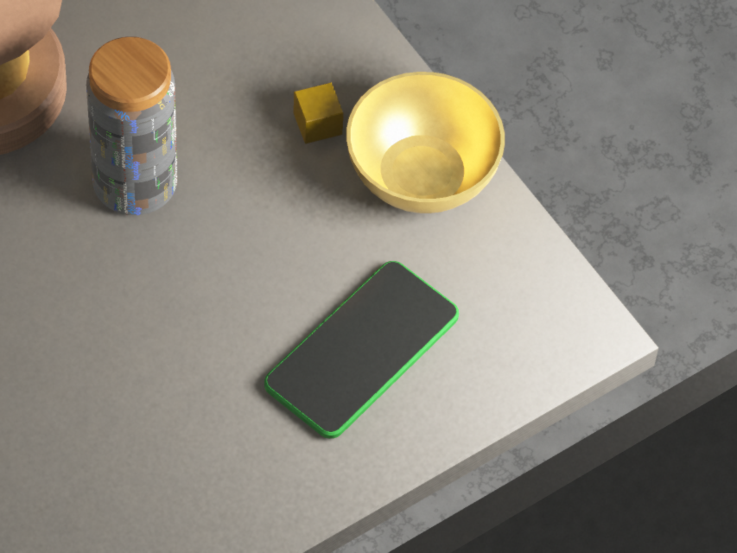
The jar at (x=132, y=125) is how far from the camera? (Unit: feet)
7.1 ft

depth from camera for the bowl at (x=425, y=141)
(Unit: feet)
7.6 ft

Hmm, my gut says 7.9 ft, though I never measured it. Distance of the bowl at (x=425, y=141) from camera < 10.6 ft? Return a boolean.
true

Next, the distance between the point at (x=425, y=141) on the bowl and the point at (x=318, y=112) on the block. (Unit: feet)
0.3 ft

